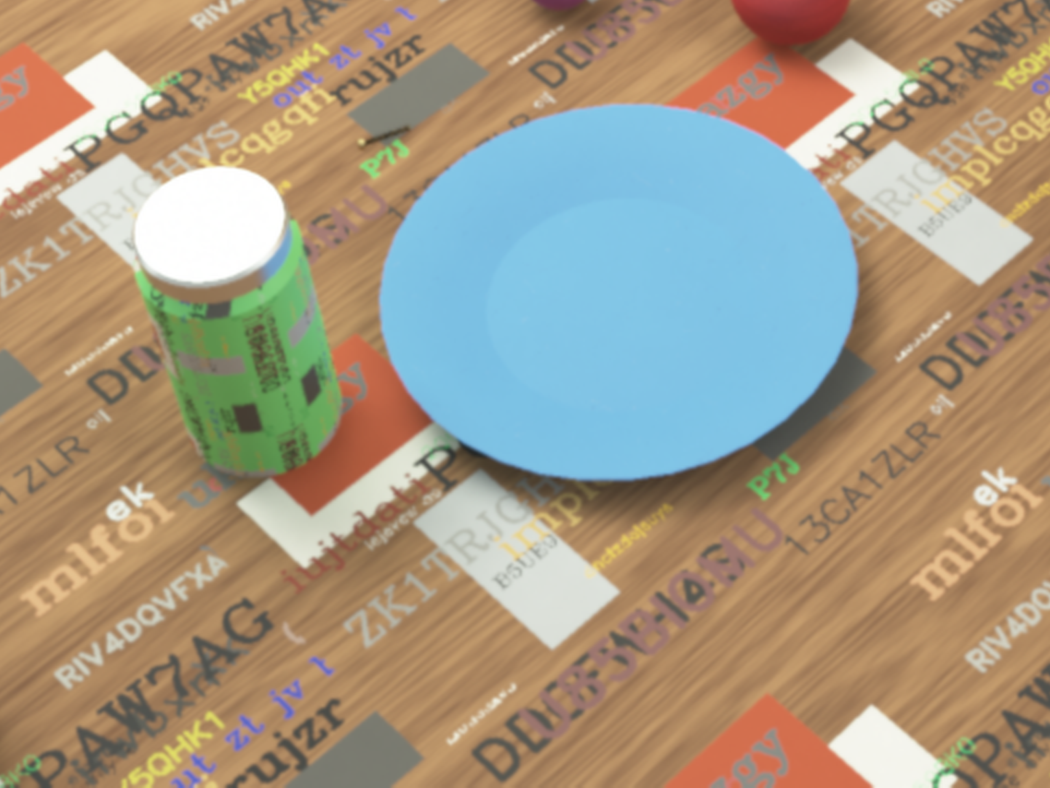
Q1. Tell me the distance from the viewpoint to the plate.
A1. 120 cm

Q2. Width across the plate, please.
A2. 21.9 cm

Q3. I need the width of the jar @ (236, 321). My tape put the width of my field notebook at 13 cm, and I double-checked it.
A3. 6.7 cm

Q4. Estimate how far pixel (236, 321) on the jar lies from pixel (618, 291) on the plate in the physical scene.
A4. 21 cm

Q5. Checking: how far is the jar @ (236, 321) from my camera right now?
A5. 104.9 cm

